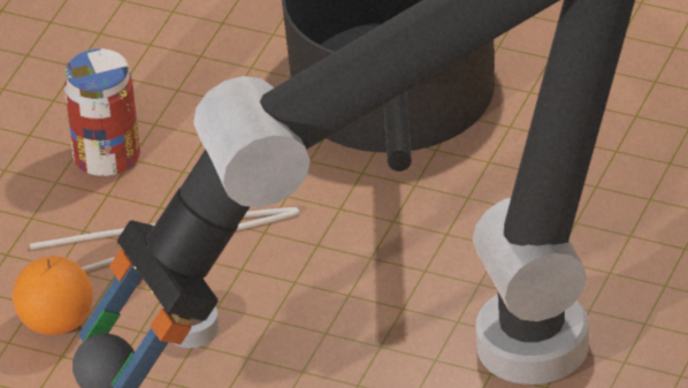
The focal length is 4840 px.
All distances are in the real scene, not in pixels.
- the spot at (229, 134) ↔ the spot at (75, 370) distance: 27 cm
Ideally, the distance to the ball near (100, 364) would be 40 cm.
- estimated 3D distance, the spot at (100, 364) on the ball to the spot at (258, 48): 61 cm
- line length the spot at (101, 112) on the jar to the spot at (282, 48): 26 cm
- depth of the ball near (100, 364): 415 cm
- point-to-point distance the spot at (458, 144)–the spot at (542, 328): 32 cm
